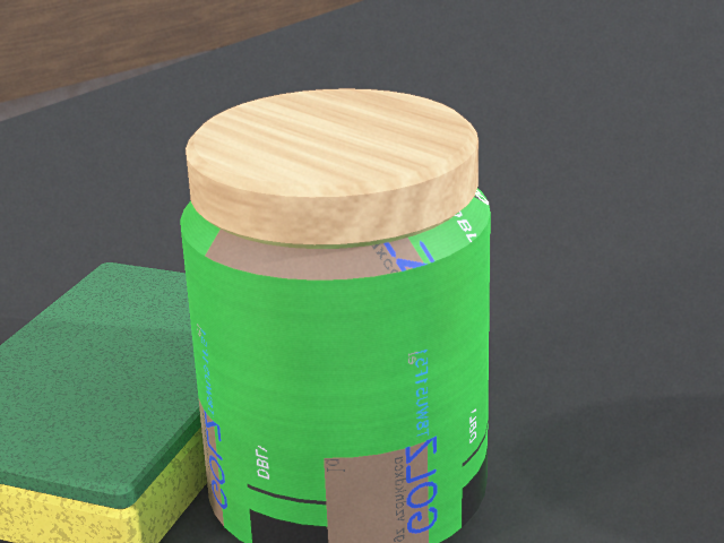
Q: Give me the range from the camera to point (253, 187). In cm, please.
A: 27.6
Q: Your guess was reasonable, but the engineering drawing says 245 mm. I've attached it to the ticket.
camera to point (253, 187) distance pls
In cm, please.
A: 24.5
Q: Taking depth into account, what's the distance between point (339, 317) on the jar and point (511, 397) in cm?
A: 10.8
